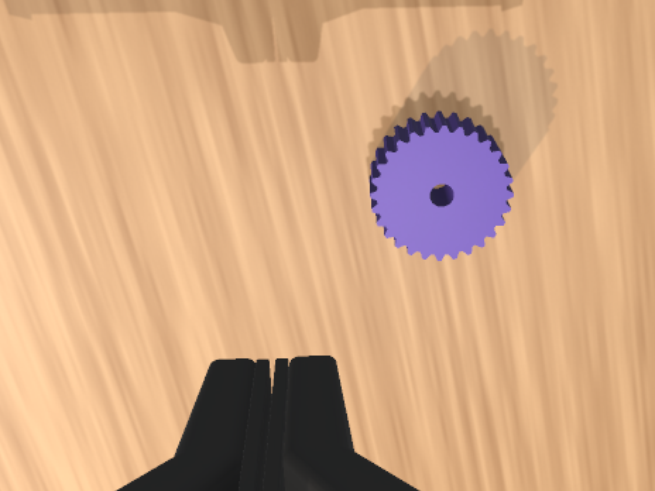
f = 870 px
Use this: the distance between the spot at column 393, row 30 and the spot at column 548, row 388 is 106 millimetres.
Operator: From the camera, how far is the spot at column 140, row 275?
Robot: 228 millimetres
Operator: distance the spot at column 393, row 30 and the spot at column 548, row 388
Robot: 106 millimetres
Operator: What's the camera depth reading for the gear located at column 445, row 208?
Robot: 204 millimetres
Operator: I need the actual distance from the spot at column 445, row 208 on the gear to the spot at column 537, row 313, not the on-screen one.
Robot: 46 millimetres
